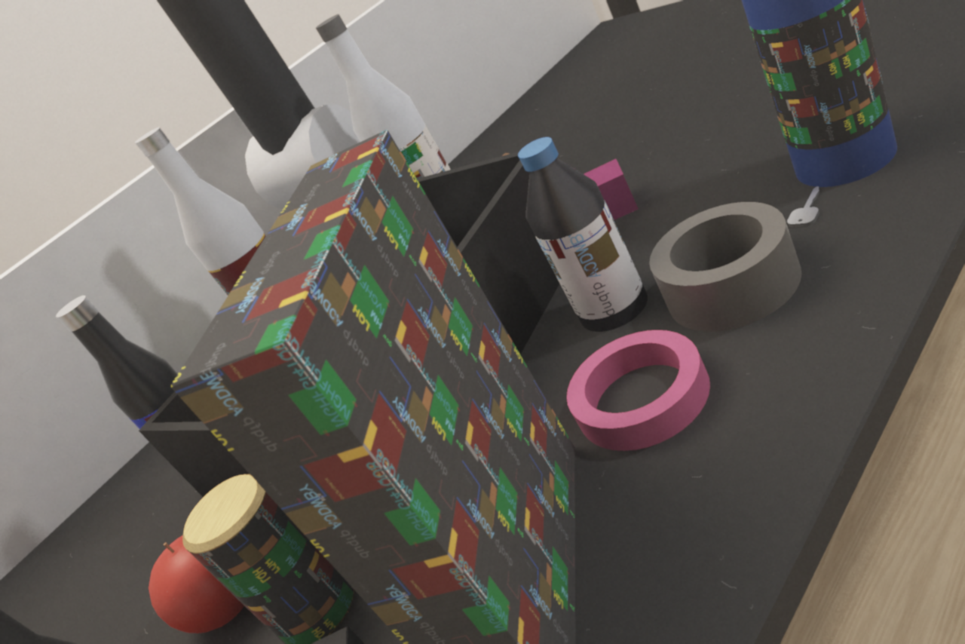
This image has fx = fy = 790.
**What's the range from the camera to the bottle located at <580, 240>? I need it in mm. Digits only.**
654

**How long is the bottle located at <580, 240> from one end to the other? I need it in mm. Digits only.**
178

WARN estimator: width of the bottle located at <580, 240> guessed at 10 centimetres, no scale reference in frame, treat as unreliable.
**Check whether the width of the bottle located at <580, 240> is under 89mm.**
yes

